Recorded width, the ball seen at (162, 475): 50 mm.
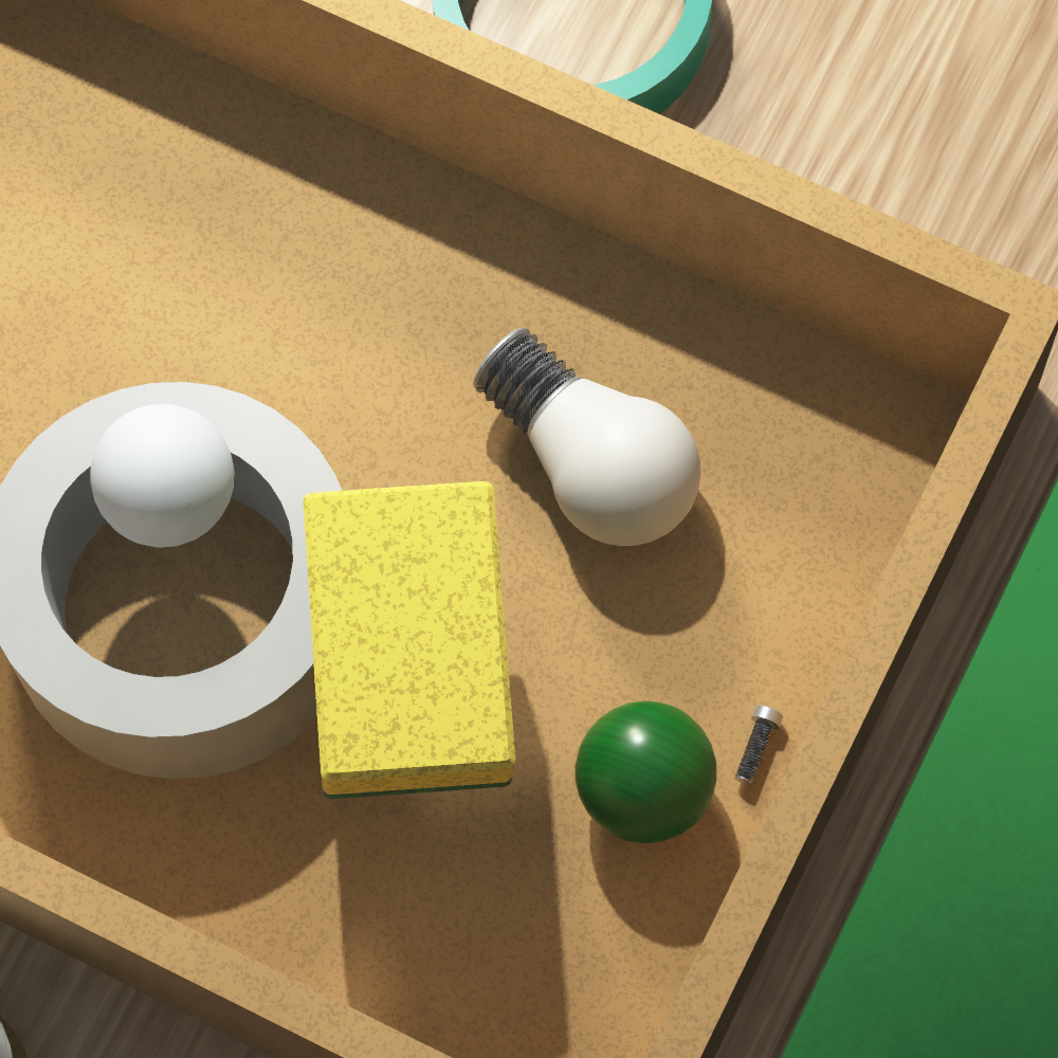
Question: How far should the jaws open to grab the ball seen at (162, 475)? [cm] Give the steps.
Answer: Physical size ≈ 5.0 cm (from the question)
There's nothing to calculate: the width is 5.0 cm.
